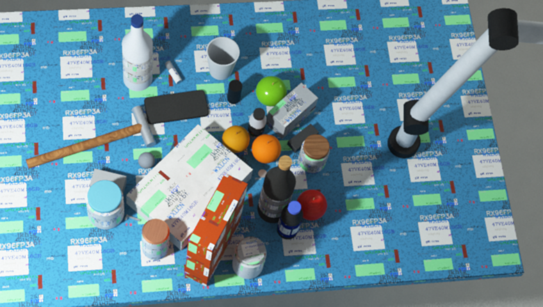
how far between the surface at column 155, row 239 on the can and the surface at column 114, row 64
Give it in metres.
0.56 meters
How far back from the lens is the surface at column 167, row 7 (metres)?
3.1 meters
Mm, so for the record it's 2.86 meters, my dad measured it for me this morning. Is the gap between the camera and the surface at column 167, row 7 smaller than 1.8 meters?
no
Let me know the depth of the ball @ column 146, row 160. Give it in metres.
2.64 meters
